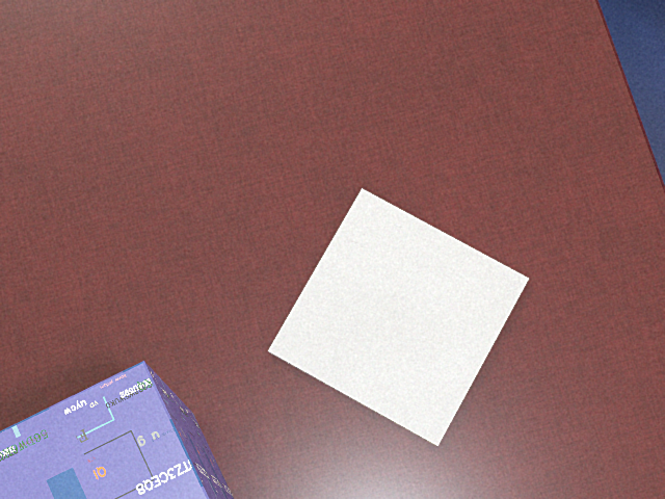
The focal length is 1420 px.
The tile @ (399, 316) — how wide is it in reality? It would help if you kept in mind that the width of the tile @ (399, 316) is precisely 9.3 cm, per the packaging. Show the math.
Actual span = 9.3 cm, as given
Answer: 9.3 cm
